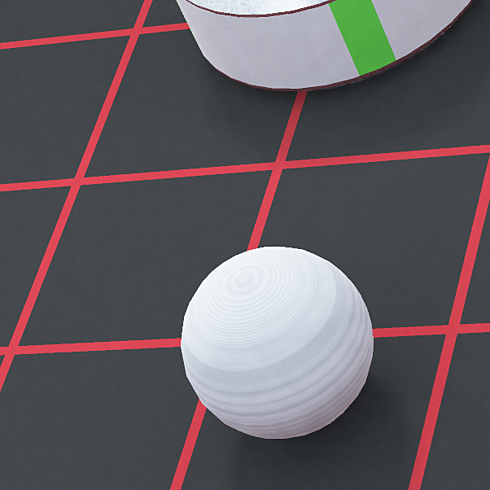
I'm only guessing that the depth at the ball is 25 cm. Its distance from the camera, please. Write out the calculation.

True size ≈ 4.2 cm
Opposite edges: (209, 409), (344, 275)
Size in the image = √((344 - 209)² + (409 - 275)²) = 190 px
Focal length ≈ 2390 px
Distance = focal length · true size / size in the image = 2390 · 4.2 / 190 = 52.8 cm
